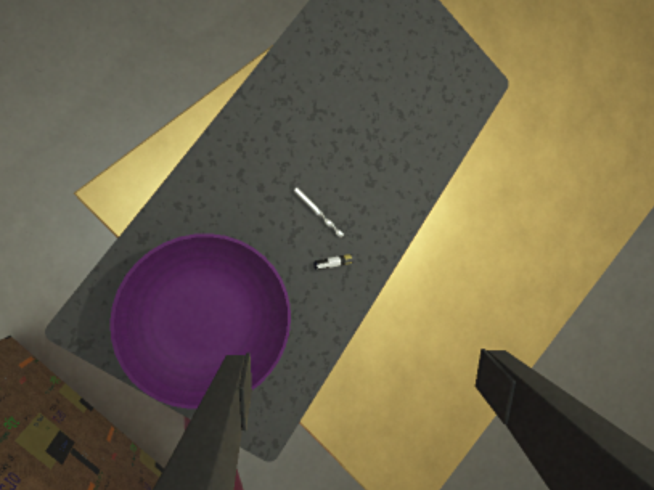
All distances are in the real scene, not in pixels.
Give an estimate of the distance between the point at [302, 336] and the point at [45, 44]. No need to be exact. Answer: ~95 cm
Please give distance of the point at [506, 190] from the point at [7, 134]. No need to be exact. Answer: ~101 cm
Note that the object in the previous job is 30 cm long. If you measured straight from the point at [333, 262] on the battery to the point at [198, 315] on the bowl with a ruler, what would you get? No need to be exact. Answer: ~15 cm
